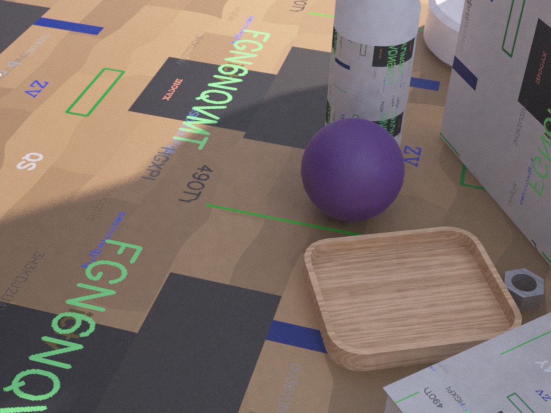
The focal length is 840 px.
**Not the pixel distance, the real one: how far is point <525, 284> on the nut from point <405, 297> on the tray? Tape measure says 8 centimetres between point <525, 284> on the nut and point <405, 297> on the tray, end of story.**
8 centimetres

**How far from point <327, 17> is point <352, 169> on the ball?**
around 33.6 centimetres

